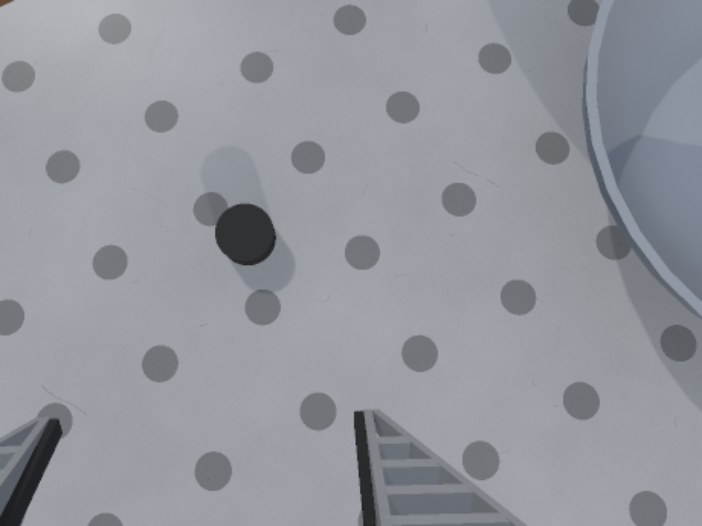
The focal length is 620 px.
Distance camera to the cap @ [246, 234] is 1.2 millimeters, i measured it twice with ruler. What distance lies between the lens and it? 1.2 millimeters can't be right. It looks like about 201 millimeters.
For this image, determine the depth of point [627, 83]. 216 millimeters
